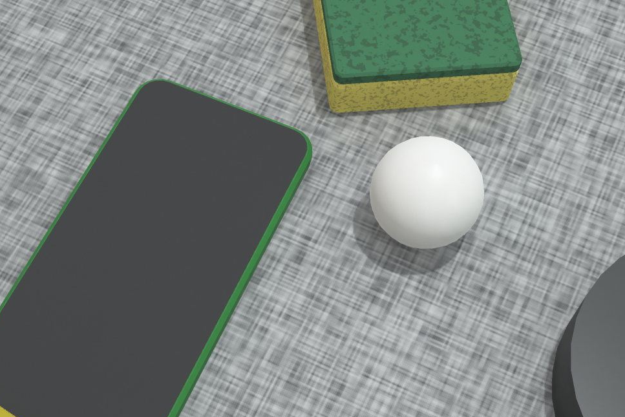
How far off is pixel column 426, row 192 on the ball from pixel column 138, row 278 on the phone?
They're about 0.104 meters apart.
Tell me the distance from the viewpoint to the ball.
Looks like 0.377 meters.
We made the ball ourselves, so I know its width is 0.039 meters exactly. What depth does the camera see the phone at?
The camera is 0.398 meters from the phone.
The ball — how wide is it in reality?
0.039 meters wide.
